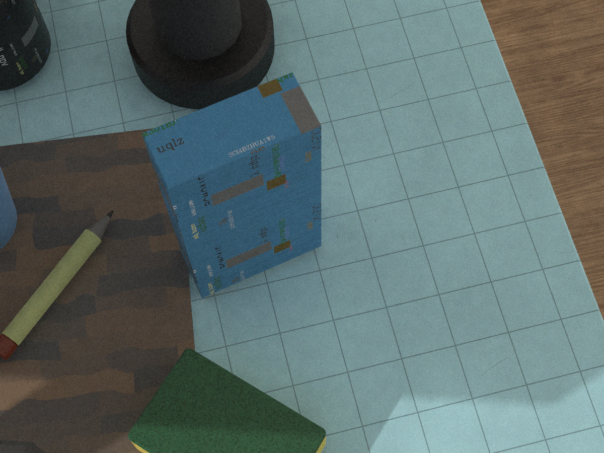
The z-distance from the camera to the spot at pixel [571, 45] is 187 cm.
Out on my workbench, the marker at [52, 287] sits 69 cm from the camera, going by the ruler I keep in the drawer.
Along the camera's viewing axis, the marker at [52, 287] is 69 cm out.
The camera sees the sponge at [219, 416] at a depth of 63 cm.
